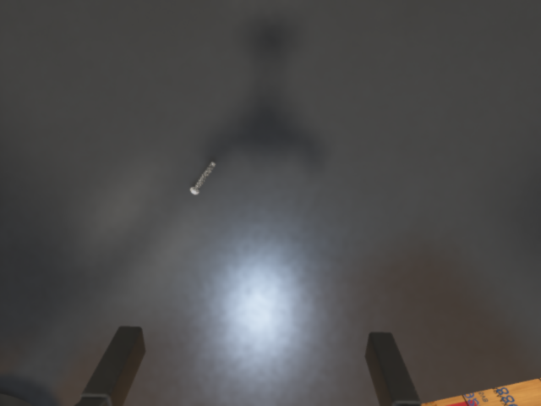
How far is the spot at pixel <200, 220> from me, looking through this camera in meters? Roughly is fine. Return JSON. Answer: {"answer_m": 0.23}
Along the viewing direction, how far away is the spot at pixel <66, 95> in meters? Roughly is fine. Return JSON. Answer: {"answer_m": 0.19}
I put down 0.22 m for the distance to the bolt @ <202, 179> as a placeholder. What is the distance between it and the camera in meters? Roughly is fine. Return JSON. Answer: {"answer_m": 0.21}
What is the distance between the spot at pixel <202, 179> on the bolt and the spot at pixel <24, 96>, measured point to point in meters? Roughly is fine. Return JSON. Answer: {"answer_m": 0.11}
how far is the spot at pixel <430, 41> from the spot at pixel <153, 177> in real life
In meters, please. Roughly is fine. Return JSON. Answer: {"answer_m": 0.17}
